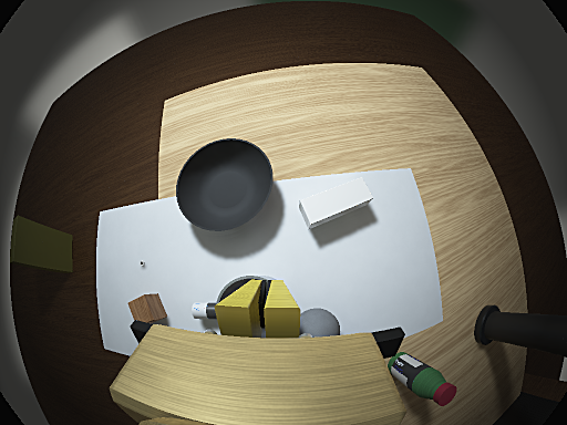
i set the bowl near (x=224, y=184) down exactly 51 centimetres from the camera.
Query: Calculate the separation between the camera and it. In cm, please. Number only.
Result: 51
